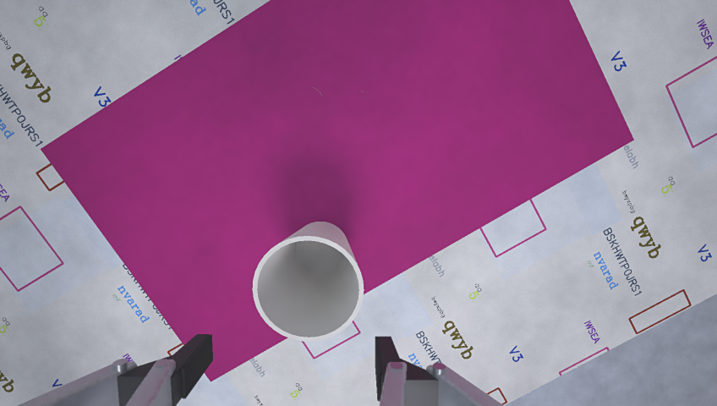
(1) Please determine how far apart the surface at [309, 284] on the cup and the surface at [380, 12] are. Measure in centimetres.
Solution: 23.1 cm
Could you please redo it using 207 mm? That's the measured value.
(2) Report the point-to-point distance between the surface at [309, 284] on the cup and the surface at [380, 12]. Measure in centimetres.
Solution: 20.7 cm
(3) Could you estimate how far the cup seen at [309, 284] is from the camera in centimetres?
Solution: 27.7 cm
